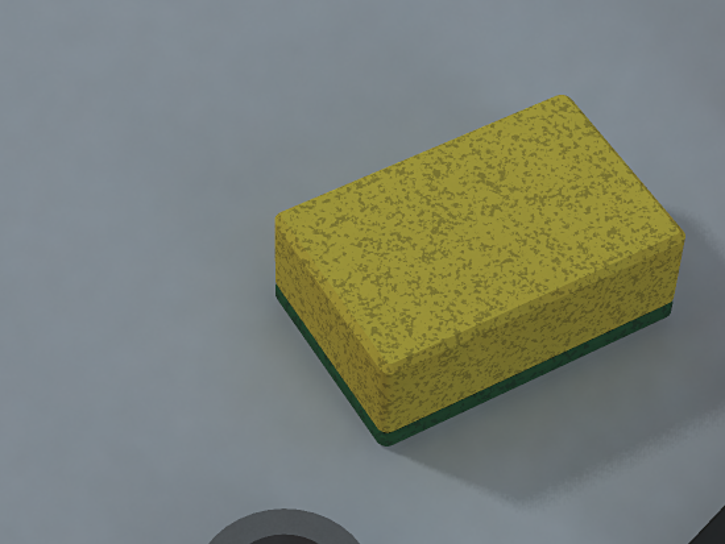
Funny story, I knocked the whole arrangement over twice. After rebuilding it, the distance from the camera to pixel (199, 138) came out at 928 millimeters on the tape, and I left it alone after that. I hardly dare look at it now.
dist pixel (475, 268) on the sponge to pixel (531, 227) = 27 millimeters
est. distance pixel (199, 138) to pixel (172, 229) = 46 millimeters
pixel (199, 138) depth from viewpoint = 928 millimeters
